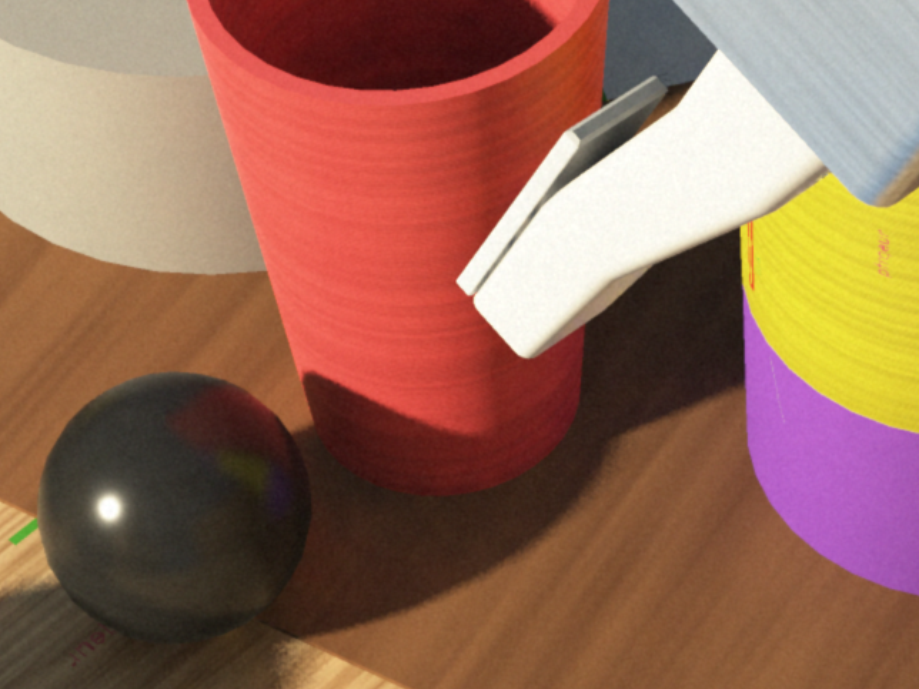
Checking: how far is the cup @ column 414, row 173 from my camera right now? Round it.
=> About 61 cm
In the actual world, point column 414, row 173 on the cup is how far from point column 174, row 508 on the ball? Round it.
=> About 7 cm
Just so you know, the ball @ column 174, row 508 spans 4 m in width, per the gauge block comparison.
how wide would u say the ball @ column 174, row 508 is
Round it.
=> Roughly 4 cm. The 4 m figure must have the wrong number or unit.
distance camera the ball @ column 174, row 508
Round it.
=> About 63 cm
